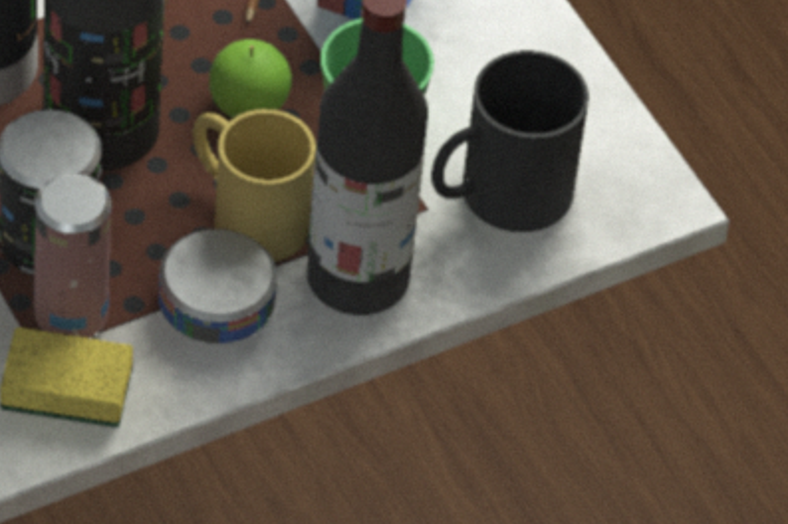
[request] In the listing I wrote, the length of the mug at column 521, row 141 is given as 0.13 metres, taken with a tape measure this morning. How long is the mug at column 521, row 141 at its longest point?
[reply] 0.13 metres.
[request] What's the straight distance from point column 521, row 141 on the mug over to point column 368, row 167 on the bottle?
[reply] 0.16 metres.
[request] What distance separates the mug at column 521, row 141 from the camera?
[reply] 3.11 metres.
